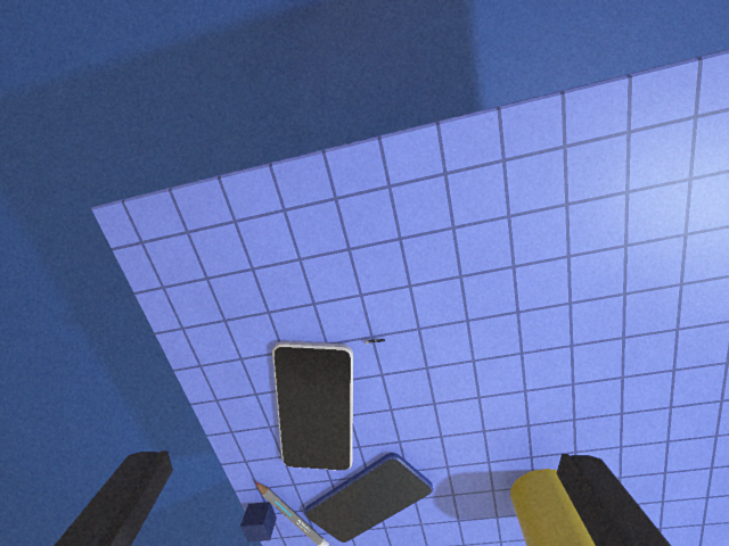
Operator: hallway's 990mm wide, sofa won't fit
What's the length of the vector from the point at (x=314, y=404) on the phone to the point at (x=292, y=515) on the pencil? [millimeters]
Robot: 171mm
